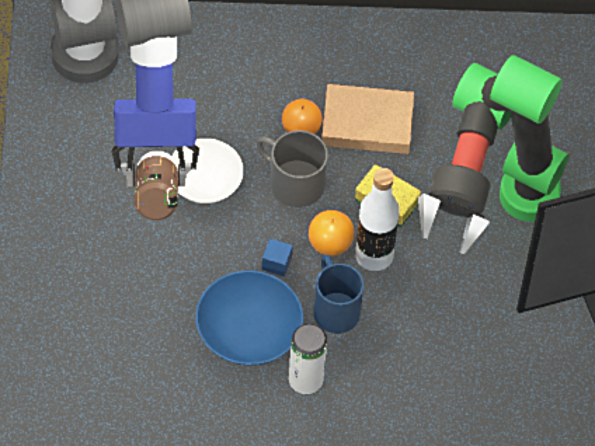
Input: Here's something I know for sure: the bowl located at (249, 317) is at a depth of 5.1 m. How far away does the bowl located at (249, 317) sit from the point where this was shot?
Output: It's 5.1 m.
